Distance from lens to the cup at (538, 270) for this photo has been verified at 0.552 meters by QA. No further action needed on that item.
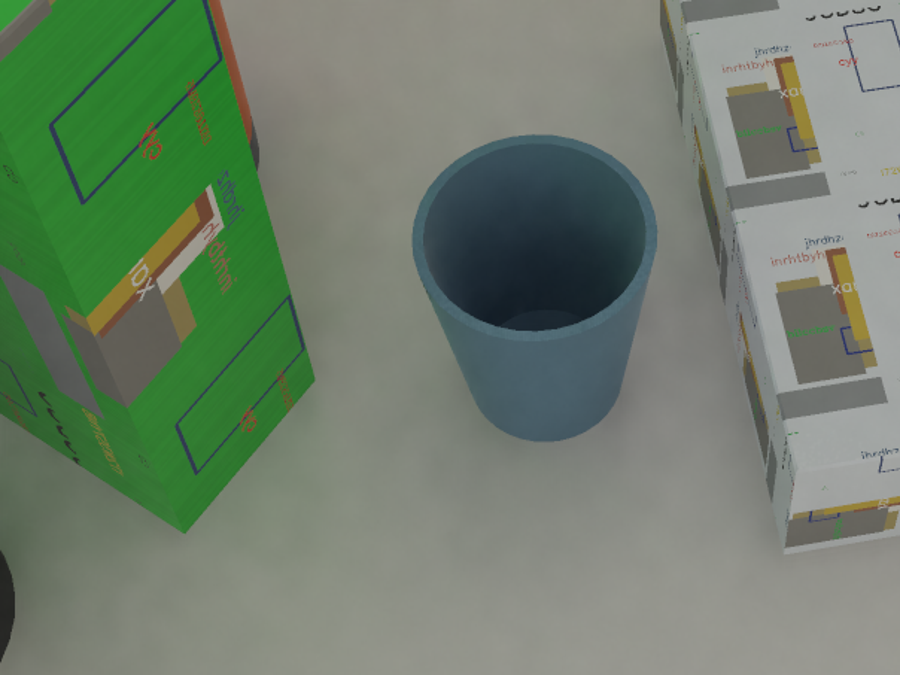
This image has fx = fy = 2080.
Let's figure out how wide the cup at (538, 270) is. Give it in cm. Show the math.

Distance = 55.2 cm (as stated)
Endpoints: (413, 254), (639, 312)
Size in pixels = sqrt((639 - 413)^2 + (312 - 254)^2) = 233 px
Actual size = distance * size in pixels / focal length = 55.2 * 233 / 2080 = 6.2 cm
